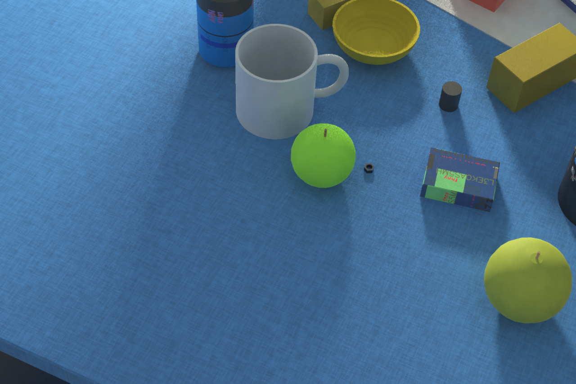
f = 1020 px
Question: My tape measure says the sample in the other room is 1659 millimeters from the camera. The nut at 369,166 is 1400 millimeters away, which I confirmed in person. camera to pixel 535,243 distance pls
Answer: about 1222 millimeters

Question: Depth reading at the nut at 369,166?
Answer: 1400 millimeters

